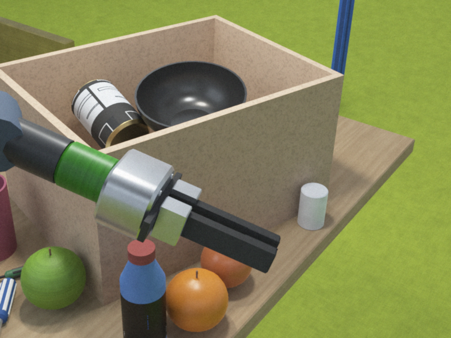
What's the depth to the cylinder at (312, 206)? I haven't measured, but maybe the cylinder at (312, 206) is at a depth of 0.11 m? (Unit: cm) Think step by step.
Physical span ≈ 7.1 cm
Opposite edges: (309, 230), (315, 183)
Apparent span = √((315 − 309)² + (230 − 183)²) = 47 px
Focal length ≈ 660 px
Distance = focal length × physical span ÷ apparent span = 660 × 7.1 ÷ 47 = 99.7 cm
